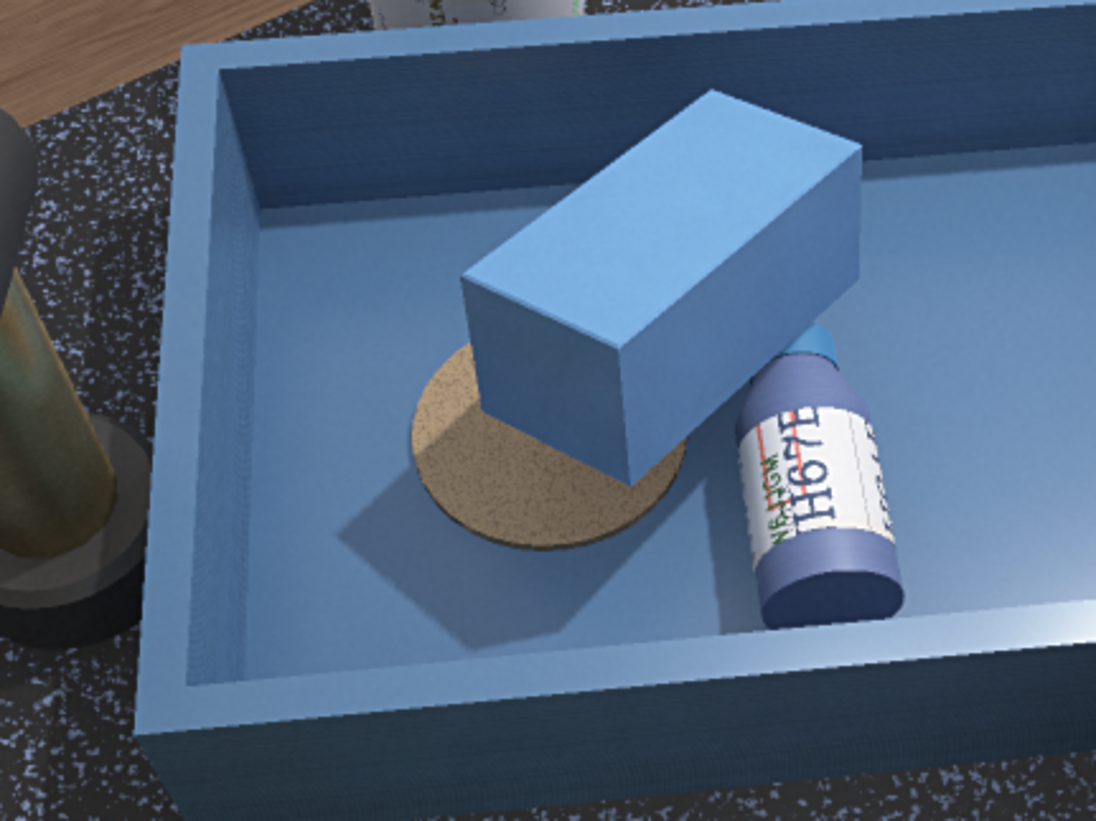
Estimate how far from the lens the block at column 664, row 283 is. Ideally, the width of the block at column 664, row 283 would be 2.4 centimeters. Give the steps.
True size ≈ 8.0 cm
Edges: (585, 183), (756, 371)
Size in the image = sqrt((756 - 585)^2 + (371 - 183)^2) = 254 px
Focal length ≈ 1850 px
Distance from the camera = focal length * true size / size in the image = 1850 * 8.0 / 254 = 58.3 cm
